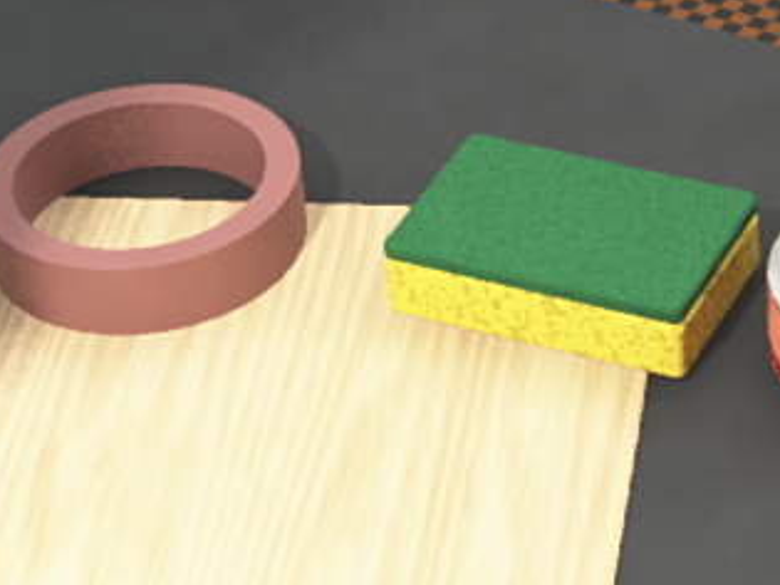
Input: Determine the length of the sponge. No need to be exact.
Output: 4 inches
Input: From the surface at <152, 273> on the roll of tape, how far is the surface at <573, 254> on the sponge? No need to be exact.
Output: 5 inches
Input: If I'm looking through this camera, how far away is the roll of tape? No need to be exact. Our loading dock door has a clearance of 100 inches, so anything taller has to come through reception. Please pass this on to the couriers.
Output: 40 inches
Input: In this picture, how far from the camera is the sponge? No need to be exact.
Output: 40 inches
